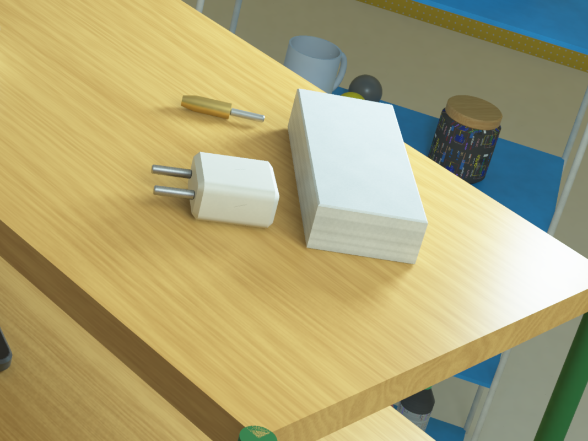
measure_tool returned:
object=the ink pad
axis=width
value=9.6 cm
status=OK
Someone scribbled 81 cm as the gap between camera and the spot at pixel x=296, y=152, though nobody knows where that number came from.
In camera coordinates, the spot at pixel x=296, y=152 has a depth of 71.6 cm.
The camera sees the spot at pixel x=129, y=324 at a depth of 57.2 cm.
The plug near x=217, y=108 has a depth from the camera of 74.1 cm.
